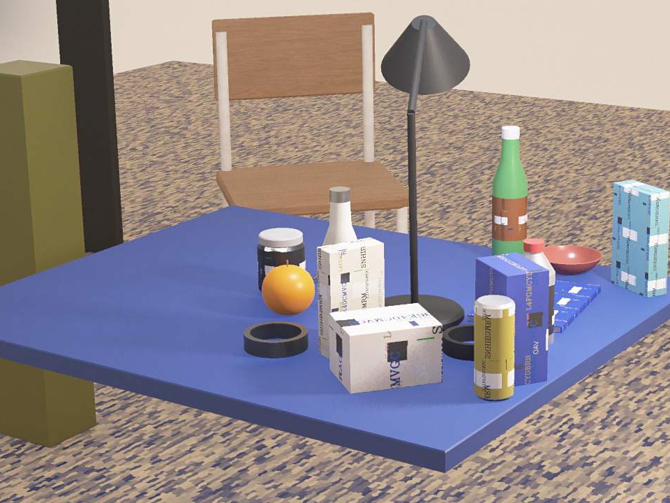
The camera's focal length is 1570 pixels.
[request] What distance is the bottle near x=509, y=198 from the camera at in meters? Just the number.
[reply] 2.65
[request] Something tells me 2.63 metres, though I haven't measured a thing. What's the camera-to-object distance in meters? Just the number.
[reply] 2.65
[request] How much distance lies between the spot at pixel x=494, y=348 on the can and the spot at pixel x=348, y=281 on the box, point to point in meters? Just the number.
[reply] 0.27
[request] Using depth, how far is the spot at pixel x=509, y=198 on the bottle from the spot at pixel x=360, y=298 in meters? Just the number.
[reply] 0.51
